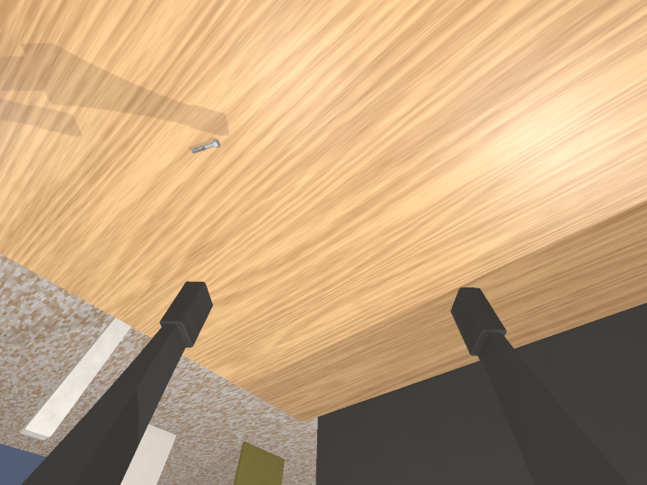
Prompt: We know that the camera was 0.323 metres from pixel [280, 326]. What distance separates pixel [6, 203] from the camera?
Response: 0.236 metres.

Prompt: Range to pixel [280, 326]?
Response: 0.323 metres.

